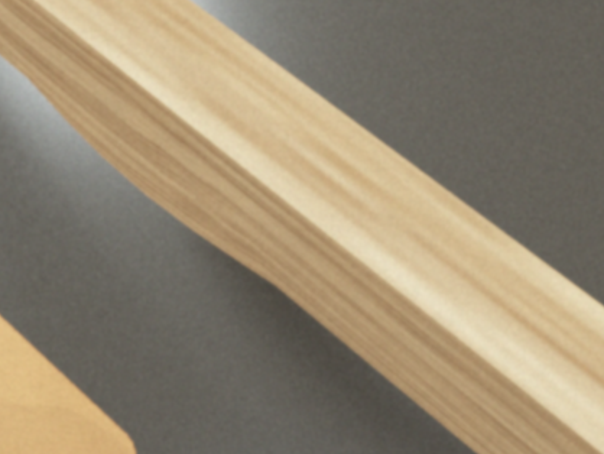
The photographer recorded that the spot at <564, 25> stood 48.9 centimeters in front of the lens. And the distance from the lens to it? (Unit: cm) 48.9 centimeters
